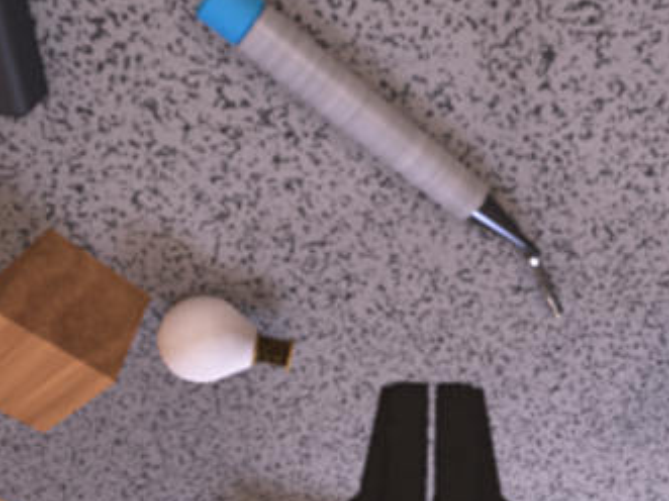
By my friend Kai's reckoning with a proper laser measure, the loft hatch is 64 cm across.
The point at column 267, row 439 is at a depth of 27 cm.
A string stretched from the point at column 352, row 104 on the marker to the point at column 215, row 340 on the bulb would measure 8 cm.
